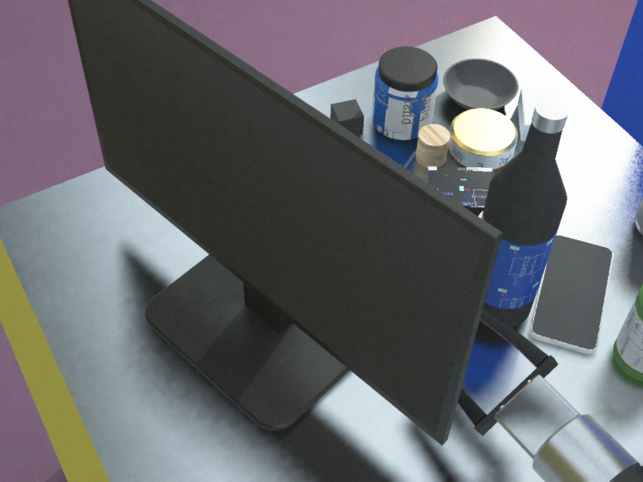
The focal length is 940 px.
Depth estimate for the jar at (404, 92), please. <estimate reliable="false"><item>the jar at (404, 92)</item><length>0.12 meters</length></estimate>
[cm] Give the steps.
Actual size ≈ 11.8 cm
Opposite edges: (397, 138), (410, 47)
Size in the image = √((410 − 397)² + (138 − 47)²) = 92 px
Distance = focal length × actual size ÷ size in the image = 940 × 11.8 ÷ 92 = 120.6 cm
